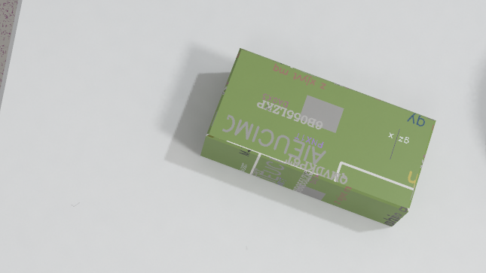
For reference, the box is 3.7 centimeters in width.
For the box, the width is 3.7 centimeters.
